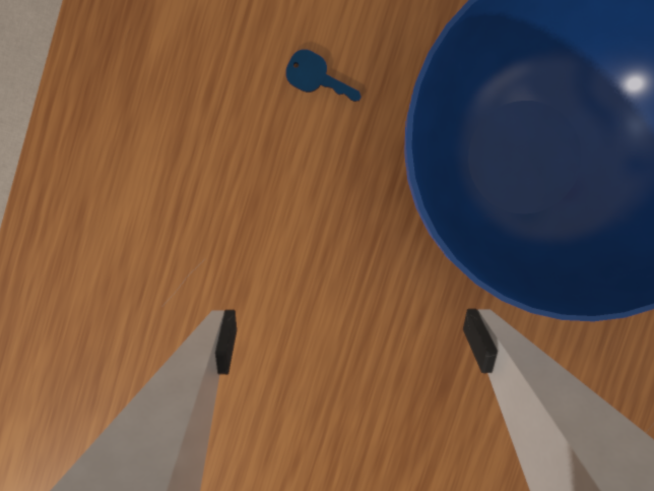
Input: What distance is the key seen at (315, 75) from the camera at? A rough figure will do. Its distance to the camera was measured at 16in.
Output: 16in.
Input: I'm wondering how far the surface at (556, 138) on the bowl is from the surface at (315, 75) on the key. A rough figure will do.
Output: 9in.
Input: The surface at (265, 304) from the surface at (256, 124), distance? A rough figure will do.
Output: 6in.
